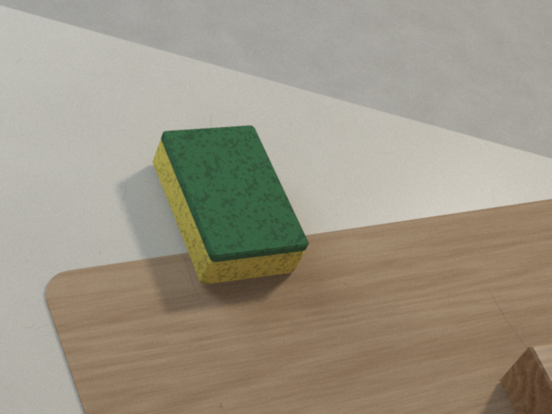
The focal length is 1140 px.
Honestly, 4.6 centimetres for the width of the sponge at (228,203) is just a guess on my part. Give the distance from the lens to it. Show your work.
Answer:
Actual span ≈ 6.1 cm
Edges: (176, 222), (280, 181)
Span in the image = √((280 − 176)² + (222 − 181)²) = 112 px
Distance from the camera = focal length × actual span / span in the image = 1140 × 6.1 / 112 = 62.1 cm
